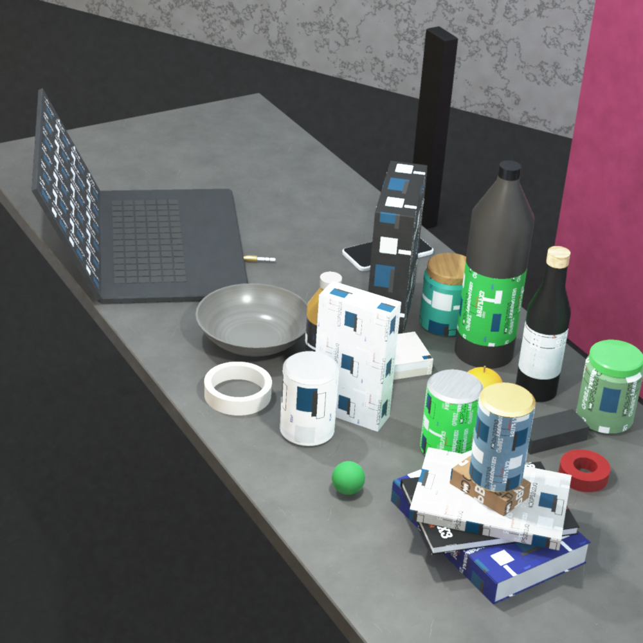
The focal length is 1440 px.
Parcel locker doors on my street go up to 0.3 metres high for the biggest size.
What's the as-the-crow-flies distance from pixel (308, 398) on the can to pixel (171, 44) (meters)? 3.43 metres
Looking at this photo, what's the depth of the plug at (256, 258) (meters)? 2.32 metres
